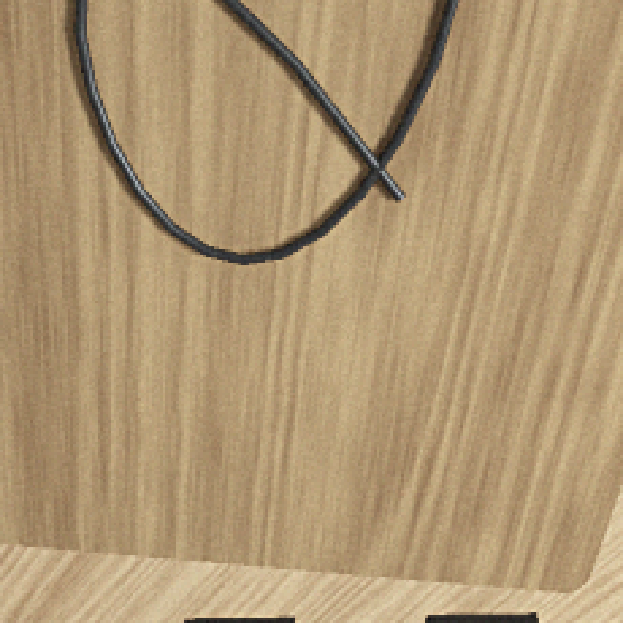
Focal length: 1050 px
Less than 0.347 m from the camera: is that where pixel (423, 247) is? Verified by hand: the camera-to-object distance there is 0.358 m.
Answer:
nope
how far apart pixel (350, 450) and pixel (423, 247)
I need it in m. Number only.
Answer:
0.085
